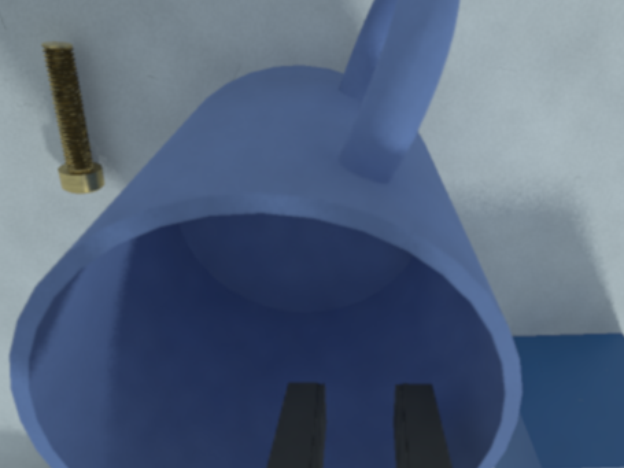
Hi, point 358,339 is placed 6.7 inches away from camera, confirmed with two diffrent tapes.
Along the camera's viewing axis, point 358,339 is 6.7 inches out.
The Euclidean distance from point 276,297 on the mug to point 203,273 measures 1.1 inches.
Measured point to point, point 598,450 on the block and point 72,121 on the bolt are 7.3 inches apart.
